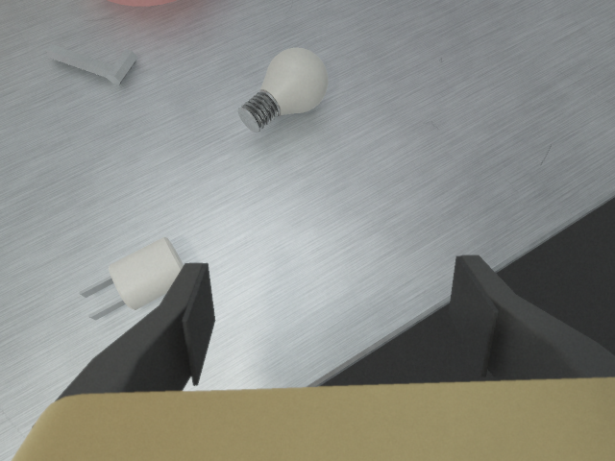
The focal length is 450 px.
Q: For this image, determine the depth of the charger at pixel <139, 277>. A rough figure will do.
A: 21 cm
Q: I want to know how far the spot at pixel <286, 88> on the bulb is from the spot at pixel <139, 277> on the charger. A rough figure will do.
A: 12 cm
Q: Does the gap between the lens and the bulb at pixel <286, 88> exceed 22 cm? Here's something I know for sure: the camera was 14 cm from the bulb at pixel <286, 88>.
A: no
